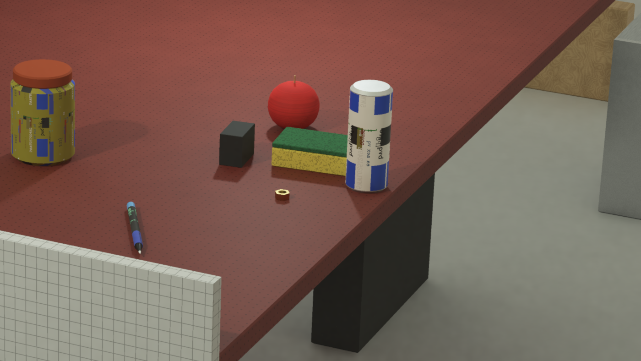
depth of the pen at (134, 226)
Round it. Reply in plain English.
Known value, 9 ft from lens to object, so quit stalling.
9 ft, going by the figure you gave.
